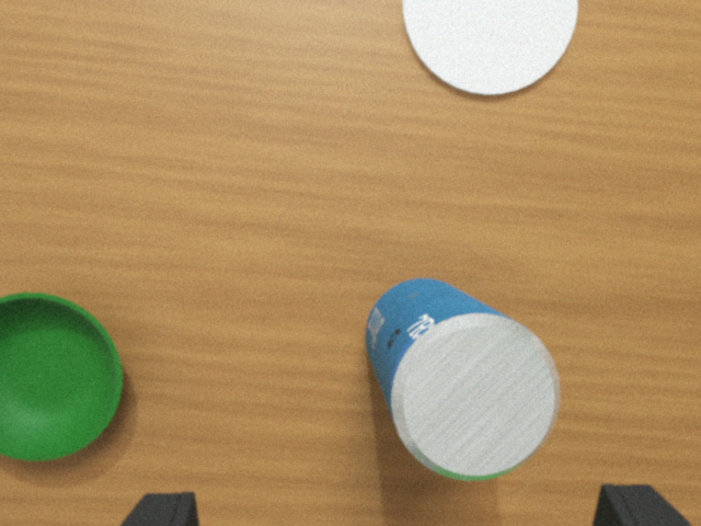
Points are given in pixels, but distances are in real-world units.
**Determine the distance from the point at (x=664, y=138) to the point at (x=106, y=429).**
about 36.2 cm

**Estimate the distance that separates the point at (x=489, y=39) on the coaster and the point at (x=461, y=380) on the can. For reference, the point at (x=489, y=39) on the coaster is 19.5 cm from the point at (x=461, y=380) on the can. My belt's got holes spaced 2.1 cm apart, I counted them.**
19.5 cm

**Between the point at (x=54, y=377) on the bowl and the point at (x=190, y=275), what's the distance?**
about 9.1 cm

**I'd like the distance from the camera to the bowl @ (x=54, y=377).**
about 32 cm

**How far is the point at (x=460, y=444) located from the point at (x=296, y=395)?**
about 13.6 cm

